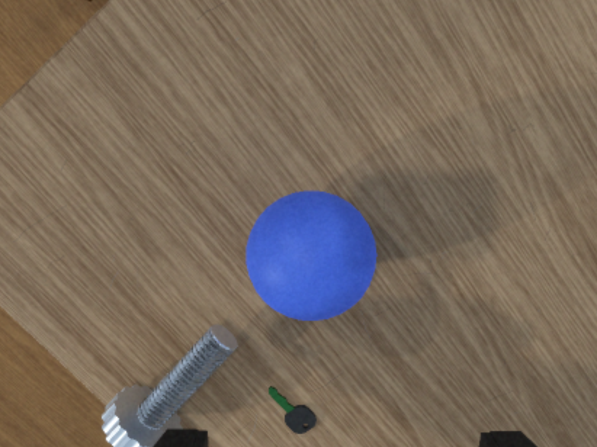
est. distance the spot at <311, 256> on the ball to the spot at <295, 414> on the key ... 144mm
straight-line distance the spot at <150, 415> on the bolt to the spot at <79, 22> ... 1039mm
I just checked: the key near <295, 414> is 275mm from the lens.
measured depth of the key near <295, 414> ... 275mm
